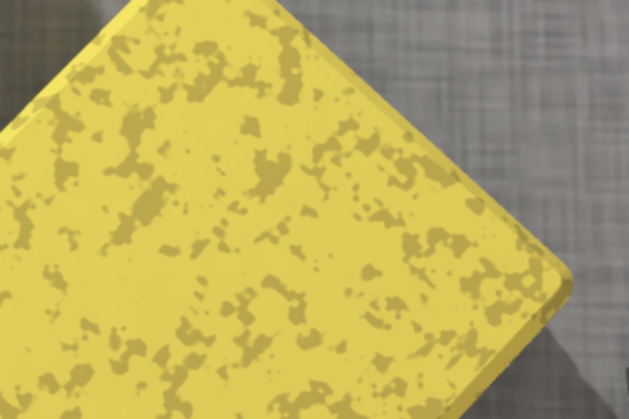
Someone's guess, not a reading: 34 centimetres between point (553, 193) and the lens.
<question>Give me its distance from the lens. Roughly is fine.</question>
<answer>48 centimetres</answer>
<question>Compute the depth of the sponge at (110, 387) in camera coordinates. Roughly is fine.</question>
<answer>44 centimetres</answer>
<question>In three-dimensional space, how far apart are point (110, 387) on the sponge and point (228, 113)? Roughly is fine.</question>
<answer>4 centimetres</answer>
